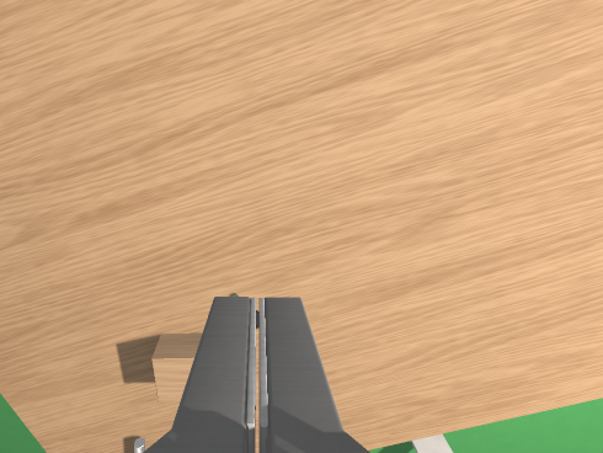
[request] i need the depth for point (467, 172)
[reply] 11.4 in
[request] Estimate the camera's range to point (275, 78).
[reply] 9.6 in
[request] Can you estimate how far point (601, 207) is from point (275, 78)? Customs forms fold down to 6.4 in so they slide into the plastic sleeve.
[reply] 11.5 in
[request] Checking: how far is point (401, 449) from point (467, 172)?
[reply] 72.9 in
